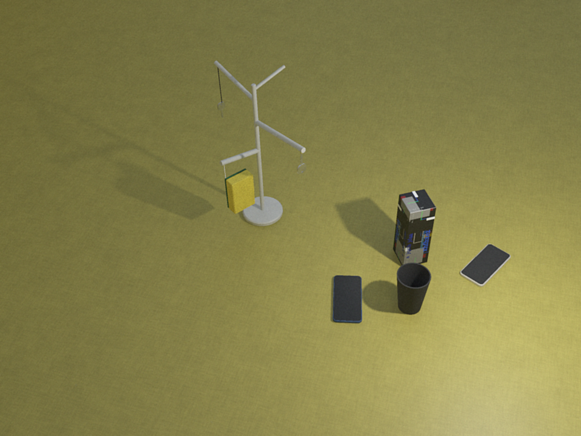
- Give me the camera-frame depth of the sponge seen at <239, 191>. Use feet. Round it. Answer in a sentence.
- The depth at the sponge seen at <239, 191> is 6 feet.
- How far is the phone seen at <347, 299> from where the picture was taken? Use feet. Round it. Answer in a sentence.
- The camera is separated from the phone seen at <347, 299> by 6 feet.
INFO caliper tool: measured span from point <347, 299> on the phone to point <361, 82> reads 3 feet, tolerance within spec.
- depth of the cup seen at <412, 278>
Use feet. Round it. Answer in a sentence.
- The cup seen at <412, 278> has a depth from the camera of 5 feet.
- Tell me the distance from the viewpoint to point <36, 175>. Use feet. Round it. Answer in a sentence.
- Point <36, 175> is at a depth of 6 feet.
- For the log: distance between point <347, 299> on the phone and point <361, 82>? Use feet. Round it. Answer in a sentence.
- Measured in 3D, the distance from point <347, 299> on the phone to point <361, 82> is 3 feet.
